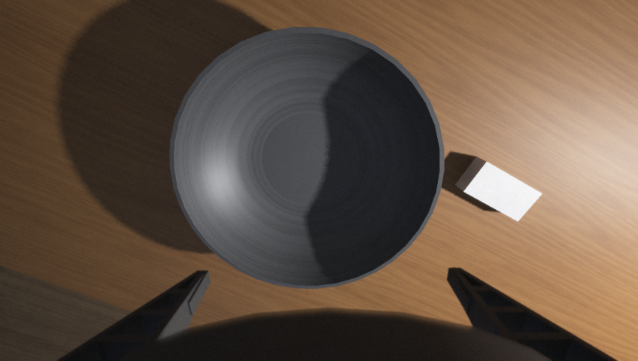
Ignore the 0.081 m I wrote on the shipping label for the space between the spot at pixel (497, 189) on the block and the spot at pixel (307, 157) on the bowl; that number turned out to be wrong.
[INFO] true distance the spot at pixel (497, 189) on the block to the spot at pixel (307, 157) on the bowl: 0.159 m
